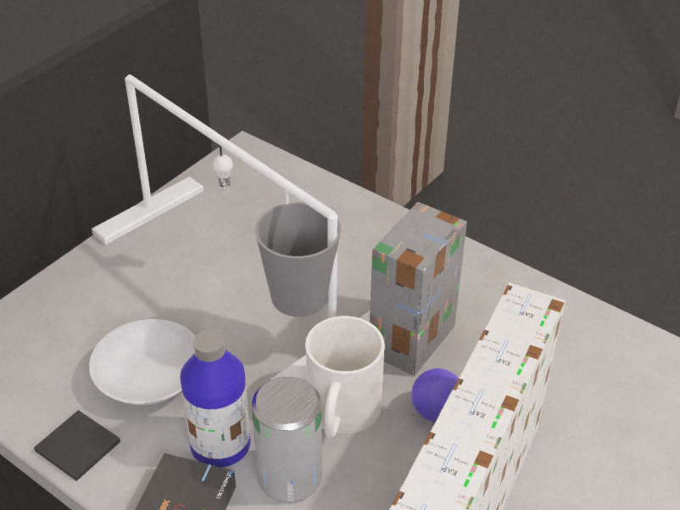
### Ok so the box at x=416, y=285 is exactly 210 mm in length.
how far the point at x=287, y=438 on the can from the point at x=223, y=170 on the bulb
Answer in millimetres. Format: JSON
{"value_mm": 378}

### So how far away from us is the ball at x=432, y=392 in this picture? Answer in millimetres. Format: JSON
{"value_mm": 1211}

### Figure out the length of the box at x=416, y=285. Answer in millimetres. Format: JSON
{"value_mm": 210}

